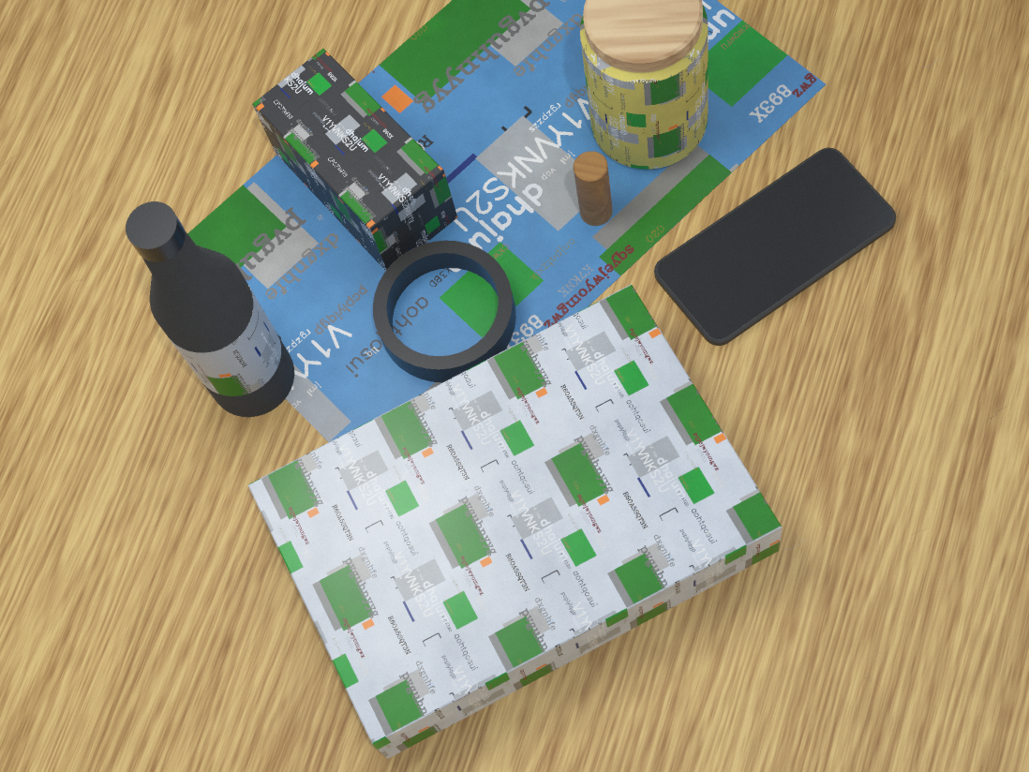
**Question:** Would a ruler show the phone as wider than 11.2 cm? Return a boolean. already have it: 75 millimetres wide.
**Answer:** False

